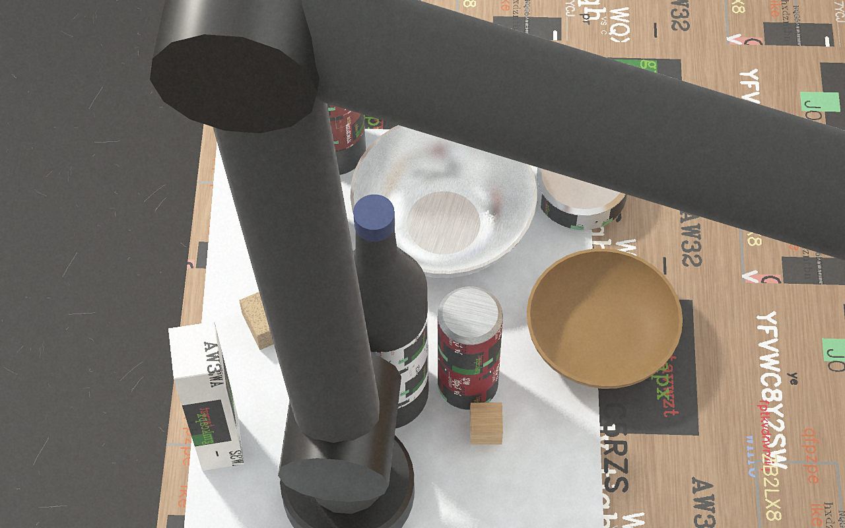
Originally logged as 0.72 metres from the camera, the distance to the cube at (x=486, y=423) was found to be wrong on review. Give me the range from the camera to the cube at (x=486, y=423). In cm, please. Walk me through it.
True size ≈ 2.7 cm
Opposite edges: (470, 423), (502, 423)
Apparent size = 502 − 470 = 32 px
Focal length ≈ 1720 px
Depth = focal length × true size ÷ apparent size = 1720 × 2.7 ÷ 32 = 145.1 cm
